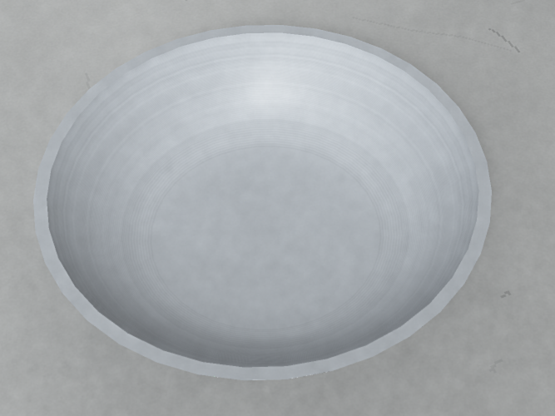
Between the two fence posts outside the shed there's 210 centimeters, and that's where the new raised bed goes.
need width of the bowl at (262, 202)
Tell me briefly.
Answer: The bowl at (262, 202) has a width of 10.4 centimeters.
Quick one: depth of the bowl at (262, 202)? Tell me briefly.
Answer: The bowl at (262, 202) has a depth from the camera of 30.4 centimeters.
